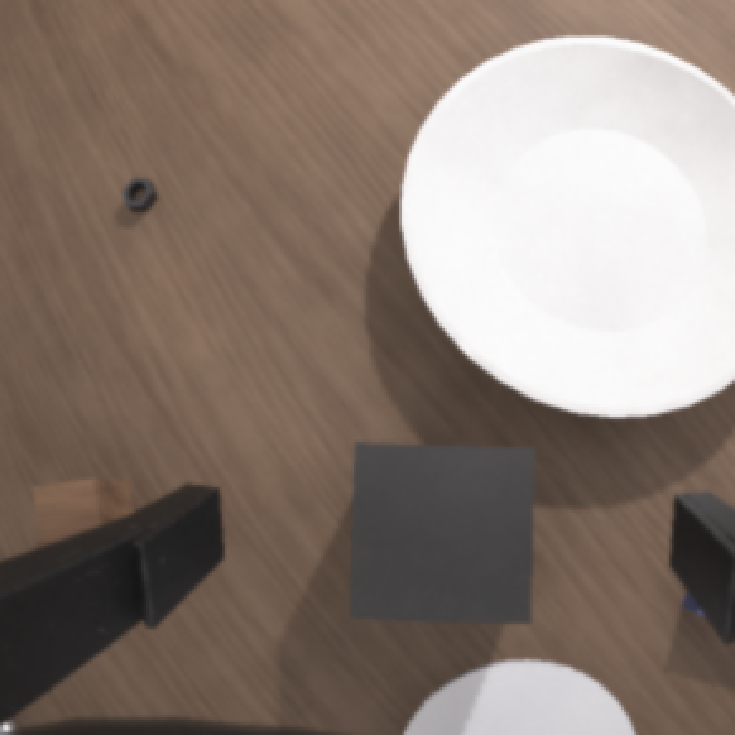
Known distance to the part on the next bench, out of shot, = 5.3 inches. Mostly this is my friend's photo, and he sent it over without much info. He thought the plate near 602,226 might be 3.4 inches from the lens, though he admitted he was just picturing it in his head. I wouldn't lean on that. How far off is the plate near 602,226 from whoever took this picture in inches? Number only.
9.6
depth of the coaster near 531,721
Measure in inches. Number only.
8.5
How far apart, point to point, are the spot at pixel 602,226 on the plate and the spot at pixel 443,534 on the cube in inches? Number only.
5.4
